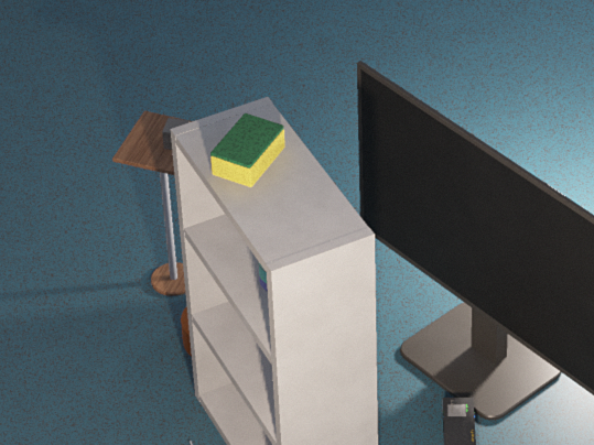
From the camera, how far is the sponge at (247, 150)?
3.1 metres.
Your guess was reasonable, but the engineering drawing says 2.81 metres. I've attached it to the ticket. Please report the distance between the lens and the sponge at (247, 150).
2.81 metres.
